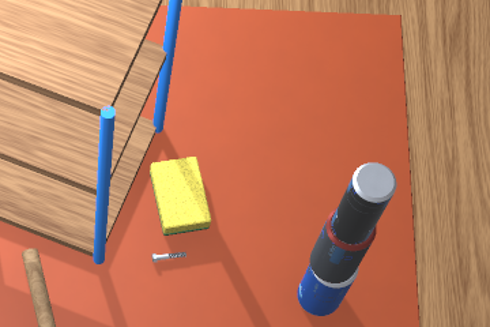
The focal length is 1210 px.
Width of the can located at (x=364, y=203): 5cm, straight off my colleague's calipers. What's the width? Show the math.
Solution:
Physical span ≈ 5.0 cm, as given
Answer: 5.0 cm
